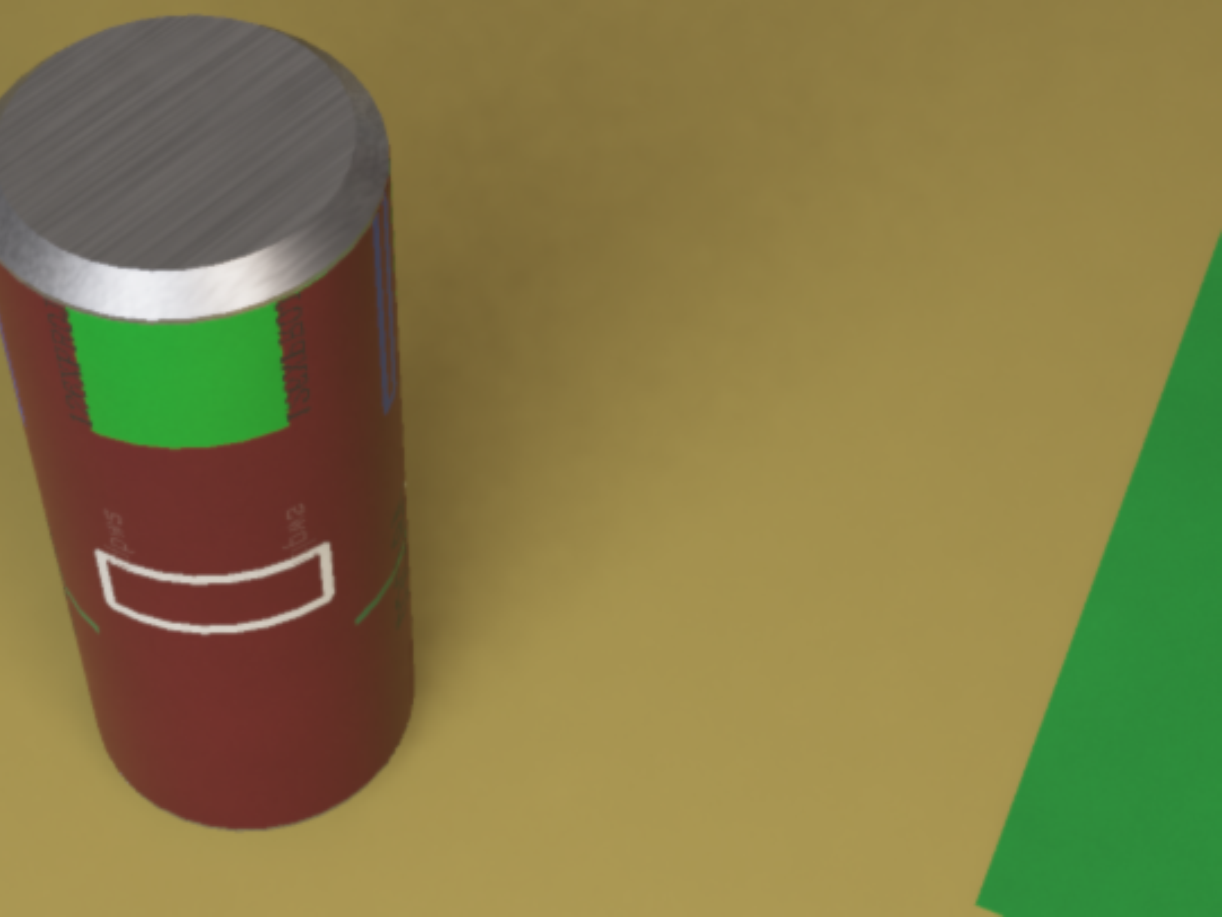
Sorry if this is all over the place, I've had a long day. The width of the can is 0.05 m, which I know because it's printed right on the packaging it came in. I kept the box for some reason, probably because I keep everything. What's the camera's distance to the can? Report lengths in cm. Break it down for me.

Real size ≈ 5.0 cm, as given
Opposite edges: (34, 466), (398, 378)
Size in the image = √((398 − 34)² + (466 − 378)²) = 374 px
Focal length ≈ 2380 px
Depth = focal length × real size ÷ size in the image = 2380 × 5.0 ÷ 374 = 31.8 cm
